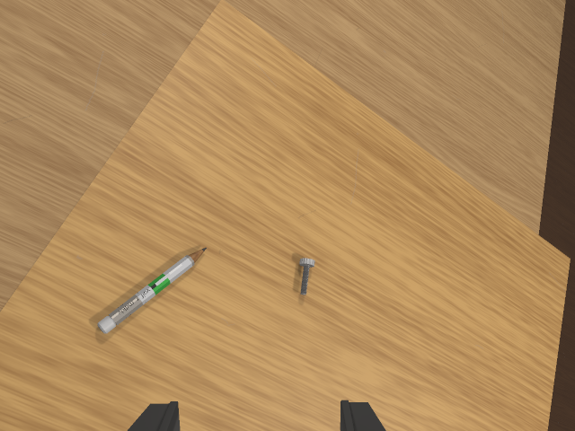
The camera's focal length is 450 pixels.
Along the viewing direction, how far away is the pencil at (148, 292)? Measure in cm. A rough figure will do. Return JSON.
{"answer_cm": 30}
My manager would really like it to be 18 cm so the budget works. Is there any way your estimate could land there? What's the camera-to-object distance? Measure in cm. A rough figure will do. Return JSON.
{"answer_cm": 30}
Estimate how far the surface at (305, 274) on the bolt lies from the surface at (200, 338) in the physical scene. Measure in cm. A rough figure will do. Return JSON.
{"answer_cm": 9}
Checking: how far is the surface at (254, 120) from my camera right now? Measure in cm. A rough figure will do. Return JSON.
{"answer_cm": 37}
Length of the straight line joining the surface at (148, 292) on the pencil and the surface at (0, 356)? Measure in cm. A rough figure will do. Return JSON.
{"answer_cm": 9}
